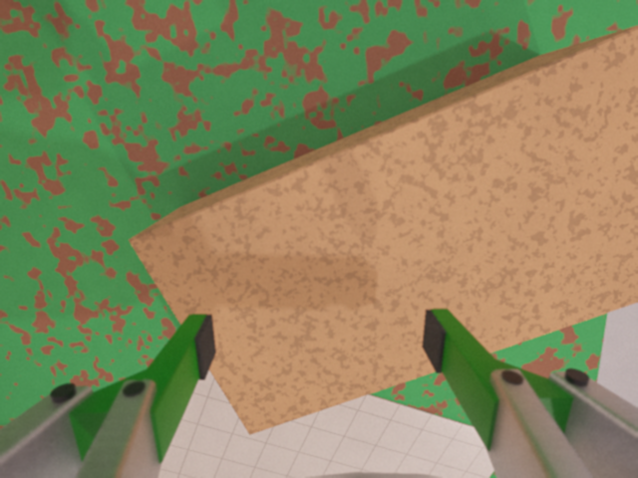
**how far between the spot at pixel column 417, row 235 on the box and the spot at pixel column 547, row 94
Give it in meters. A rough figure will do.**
0.07 m

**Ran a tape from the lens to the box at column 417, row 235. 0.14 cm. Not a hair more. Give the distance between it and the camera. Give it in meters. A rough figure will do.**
That 0.14 cm doesn't fit this picture. I'd estimate 0.14 m.

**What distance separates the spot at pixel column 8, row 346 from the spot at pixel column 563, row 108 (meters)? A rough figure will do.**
0.32 m

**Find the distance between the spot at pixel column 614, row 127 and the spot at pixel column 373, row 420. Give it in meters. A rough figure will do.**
0.21 m

